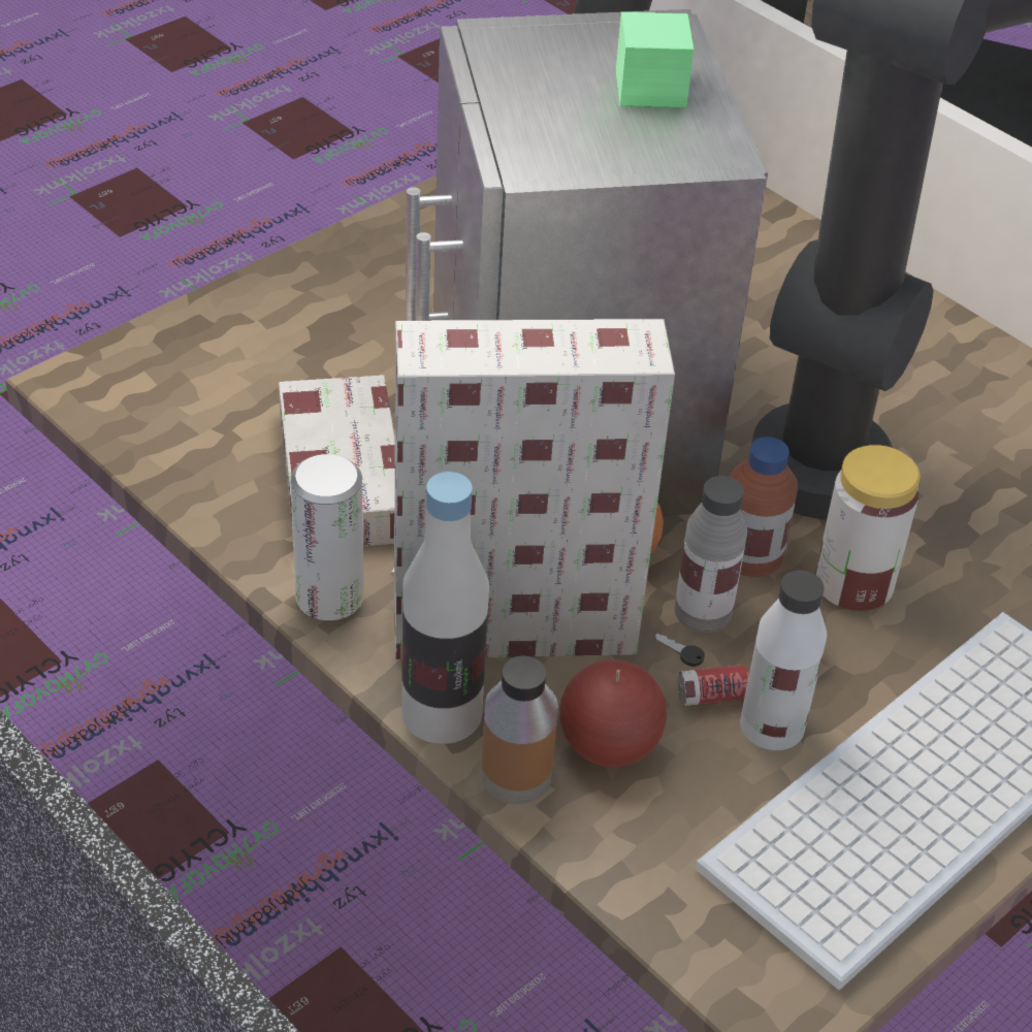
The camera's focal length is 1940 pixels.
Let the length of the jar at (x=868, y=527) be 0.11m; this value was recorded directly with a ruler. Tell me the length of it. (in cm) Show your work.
True size = 11.0 cm (given)
Answer: 11.0 cm
